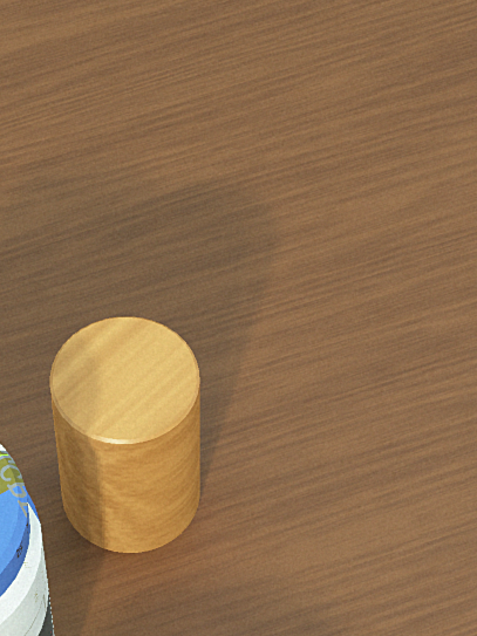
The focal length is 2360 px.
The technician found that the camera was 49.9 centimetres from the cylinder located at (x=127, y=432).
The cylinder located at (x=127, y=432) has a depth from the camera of 49.9 centimetres.
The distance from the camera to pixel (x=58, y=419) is 50.7 centimetres.
